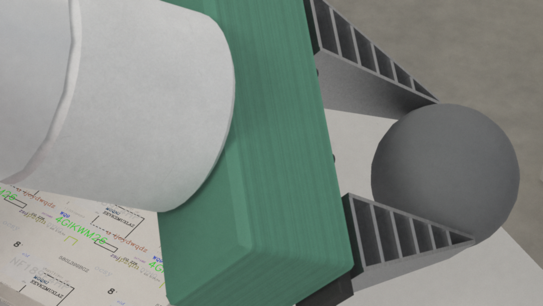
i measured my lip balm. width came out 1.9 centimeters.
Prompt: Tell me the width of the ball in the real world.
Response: That'd be about 5.5 centimeters.

